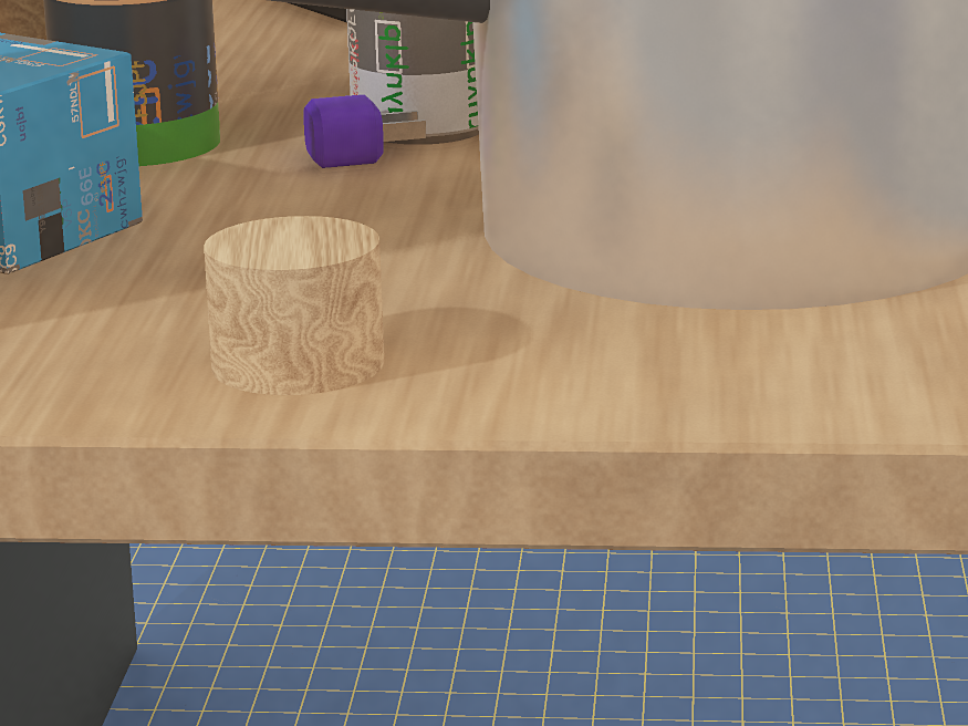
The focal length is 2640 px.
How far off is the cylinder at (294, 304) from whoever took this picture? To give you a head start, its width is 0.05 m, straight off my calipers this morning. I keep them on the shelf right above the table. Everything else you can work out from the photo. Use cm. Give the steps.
Physical span = 5.0 cm (from the question)
Endpoints: (208, 311), (381, 300)
Span in the image = √((381 − 208)² + (311 − 300)²) = 173 px
Distance = focal length × physical span ÷ span in the image = 2640 × 5.0 ÷ 173 = 76.3 cm
